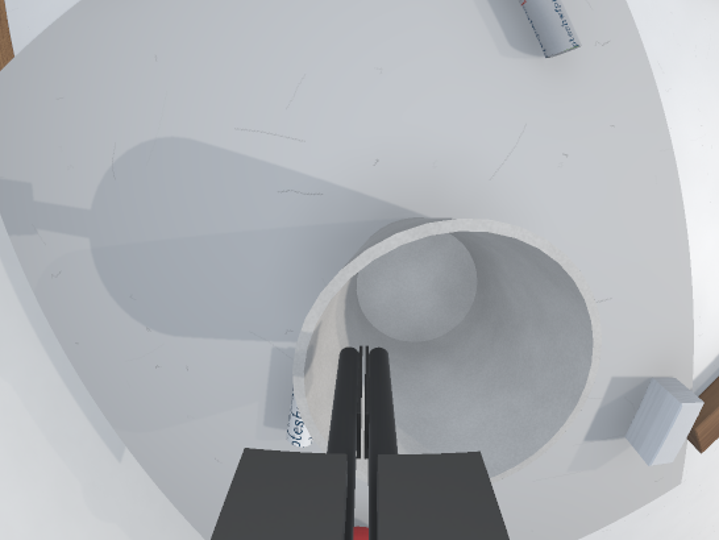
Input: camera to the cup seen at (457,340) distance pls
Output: Approximately 181 mm
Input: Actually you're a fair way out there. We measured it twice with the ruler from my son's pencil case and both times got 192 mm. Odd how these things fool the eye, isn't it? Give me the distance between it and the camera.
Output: 192 mm
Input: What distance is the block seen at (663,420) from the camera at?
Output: Approximately 196 mm
